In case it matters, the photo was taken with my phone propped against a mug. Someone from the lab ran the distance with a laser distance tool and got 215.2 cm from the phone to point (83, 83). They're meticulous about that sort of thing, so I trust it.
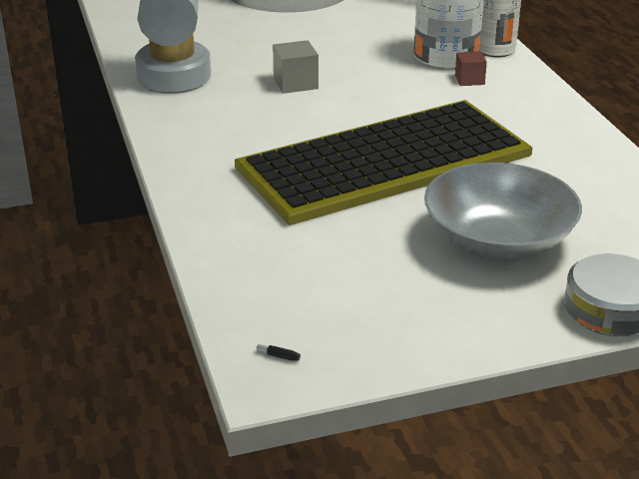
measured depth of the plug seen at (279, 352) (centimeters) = 76.6
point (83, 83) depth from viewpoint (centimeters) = 215.2
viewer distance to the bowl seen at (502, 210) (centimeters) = 91.8
